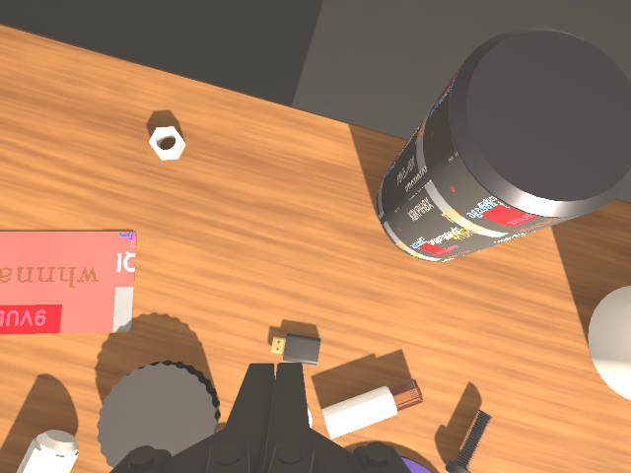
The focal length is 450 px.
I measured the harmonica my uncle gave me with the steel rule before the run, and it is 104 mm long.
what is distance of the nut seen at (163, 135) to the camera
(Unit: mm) 255 mm
